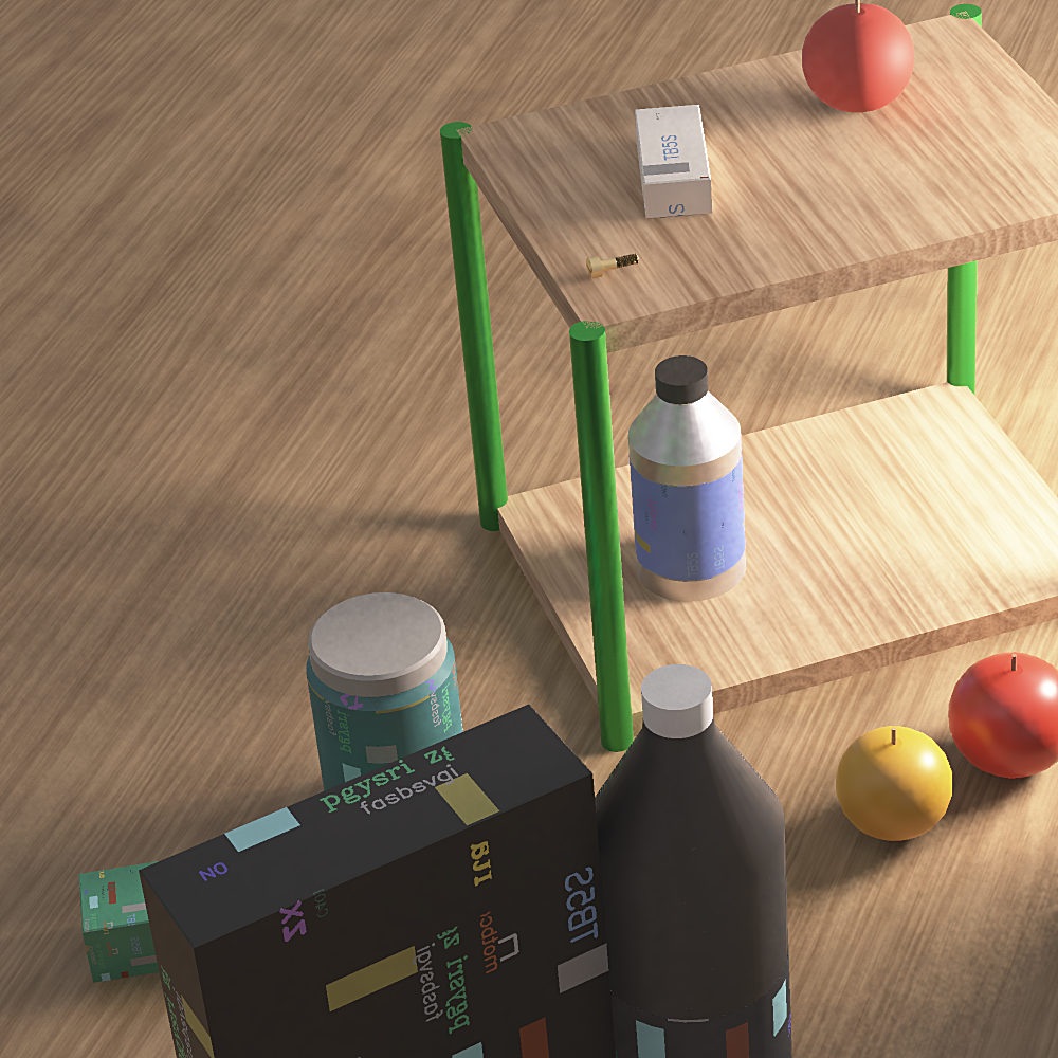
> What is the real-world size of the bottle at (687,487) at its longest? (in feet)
0.5
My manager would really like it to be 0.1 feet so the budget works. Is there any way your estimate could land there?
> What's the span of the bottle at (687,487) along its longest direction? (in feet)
0.5
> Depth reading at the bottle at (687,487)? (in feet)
5.9
